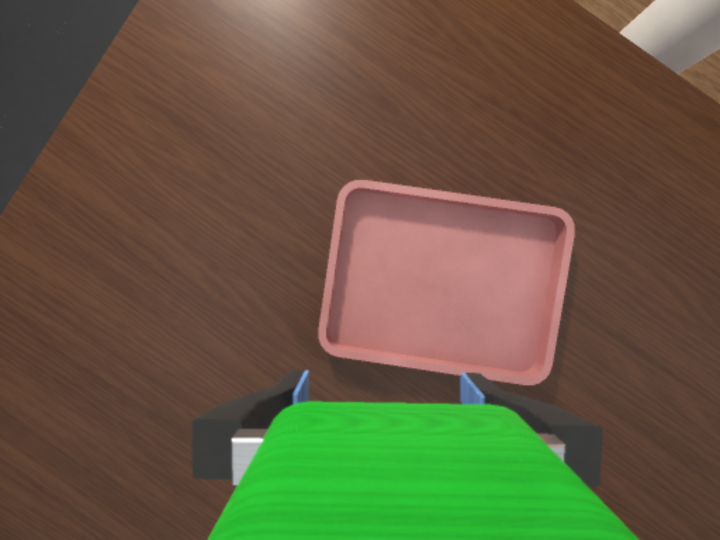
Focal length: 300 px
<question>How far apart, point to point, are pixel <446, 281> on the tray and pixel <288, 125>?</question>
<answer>Approx. 0.134 metres</answer>
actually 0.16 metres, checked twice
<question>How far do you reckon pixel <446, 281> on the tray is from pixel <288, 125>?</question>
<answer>0.16 metres</answer>
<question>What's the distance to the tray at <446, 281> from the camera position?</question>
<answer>Approx. 0.216 metres</answer>
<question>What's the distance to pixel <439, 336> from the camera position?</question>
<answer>Approx. 0.218 metres</answer>
